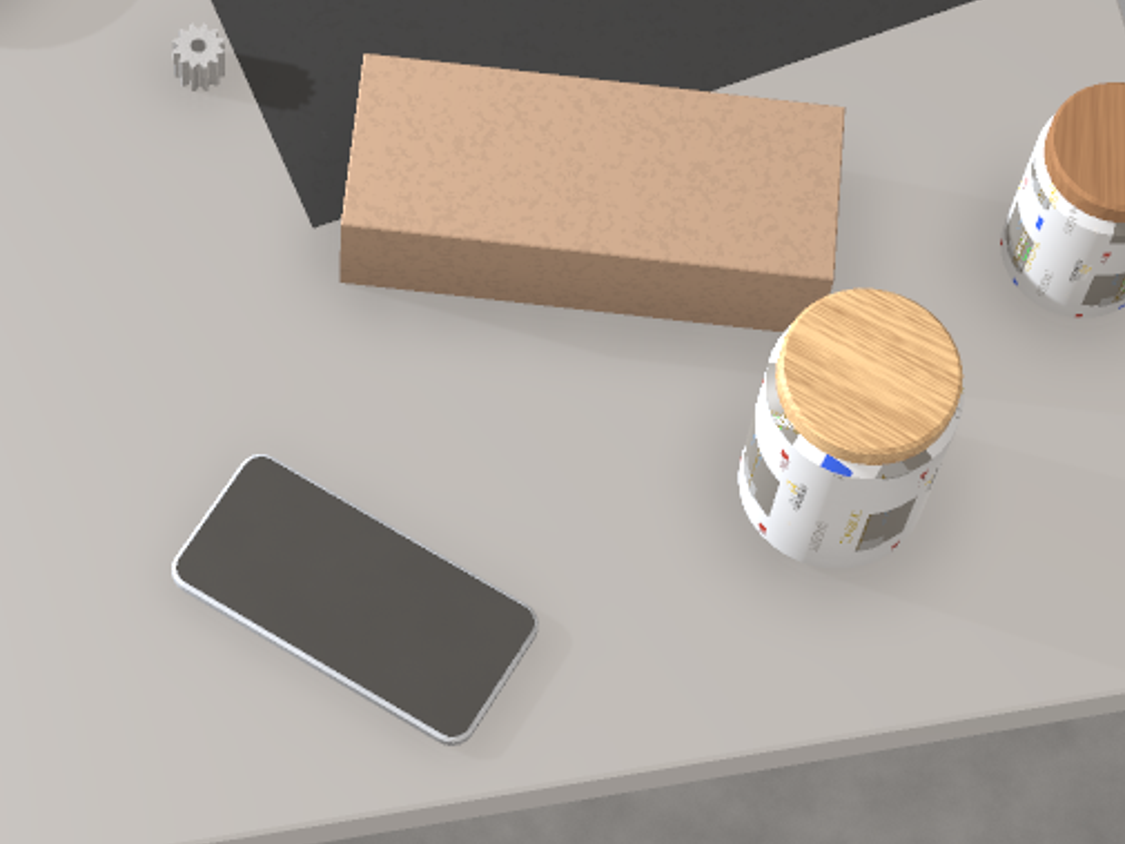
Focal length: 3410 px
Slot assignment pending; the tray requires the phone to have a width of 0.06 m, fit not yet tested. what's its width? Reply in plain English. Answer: Close to 0.08 m.
